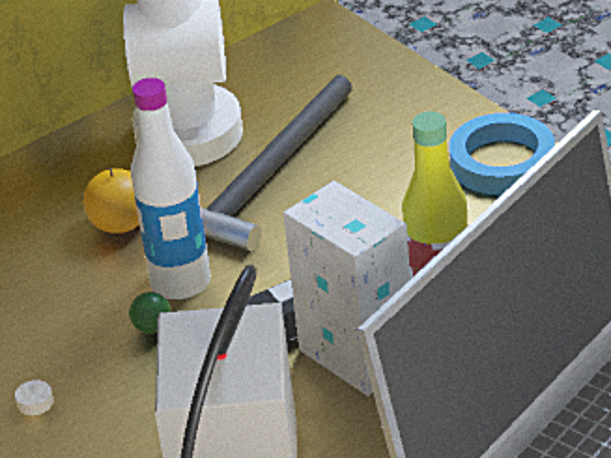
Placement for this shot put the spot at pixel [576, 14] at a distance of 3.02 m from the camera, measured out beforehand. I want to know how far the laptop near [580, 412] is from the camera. about 1.53 m
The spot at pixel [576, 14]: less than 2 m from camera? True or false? false
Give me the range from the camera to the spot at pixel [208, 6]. about 1.76 m
